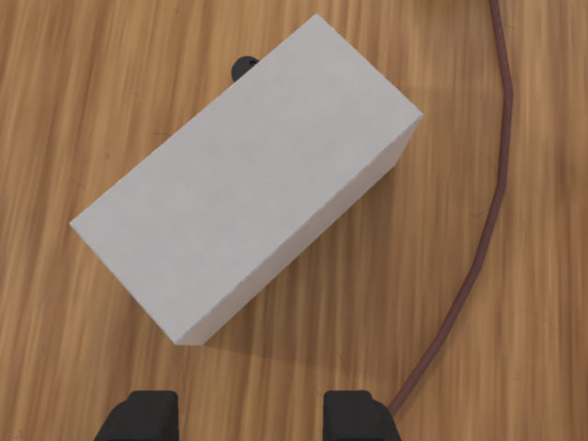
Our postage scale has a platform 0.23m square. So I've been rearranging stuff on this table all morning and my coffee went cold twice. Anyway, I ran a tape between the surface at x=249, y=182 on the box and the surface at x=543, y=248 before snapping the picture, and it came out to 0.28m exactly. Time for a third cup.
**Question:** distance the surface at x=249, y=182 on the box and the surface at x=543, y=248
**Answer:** Straight line: 0.28m.

